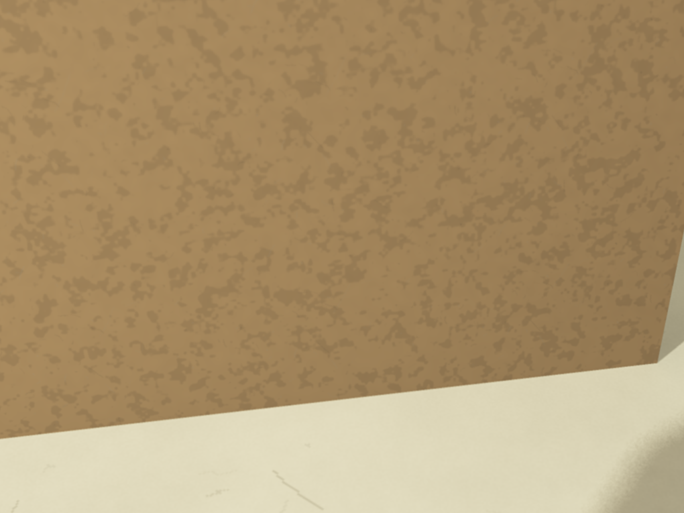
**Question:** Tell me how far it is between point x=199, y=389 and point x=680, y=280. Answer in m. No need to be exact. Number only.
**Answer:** 0.18

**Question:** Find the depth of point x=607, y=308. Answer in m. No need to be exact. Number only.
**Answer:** 0.24

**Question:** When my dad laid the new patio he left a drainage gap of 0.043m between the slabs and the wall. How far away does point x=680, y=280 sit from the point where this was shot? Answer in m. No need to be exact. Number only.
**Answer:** 0.3

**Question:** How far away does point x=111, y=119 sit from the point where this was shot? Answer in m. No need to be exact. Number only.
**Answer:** 0.19

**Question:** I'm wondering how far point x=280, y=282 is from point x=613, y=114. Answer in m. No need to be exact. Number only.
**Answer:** 0.1

